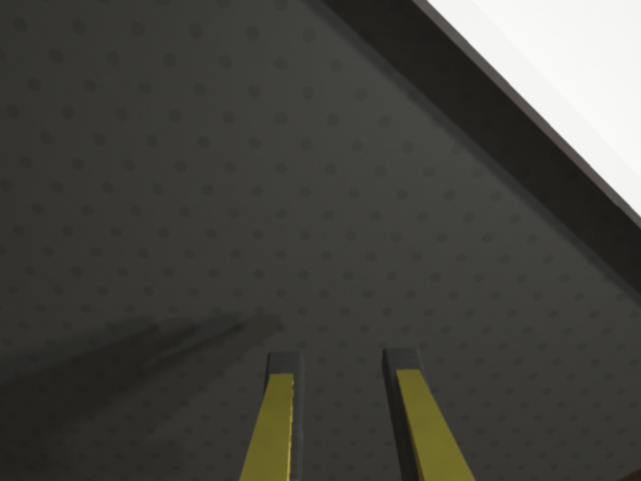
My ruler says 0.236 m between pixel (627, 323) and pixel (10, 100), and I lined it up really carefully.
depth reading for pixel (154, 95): 0.149 m
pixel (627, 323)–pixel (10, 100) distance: 0.236 m
